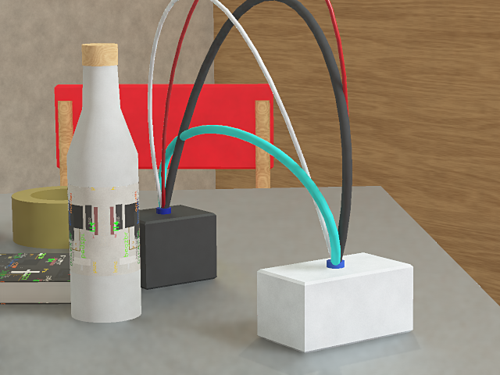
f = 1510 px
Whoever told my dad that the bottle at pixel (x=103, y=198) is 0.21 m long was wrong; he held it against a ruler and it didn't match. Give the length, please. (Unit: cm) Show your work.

Depth ≈ 125.8 cm
Edge pixels: (99, 43), (106, 322)
Apparent size = √((106 - 99)² + (322 - 43)²) = 279 px
Actual size = depth × apparent size / focal length = 125.8 × 279 / 1510 = 23.2 cm
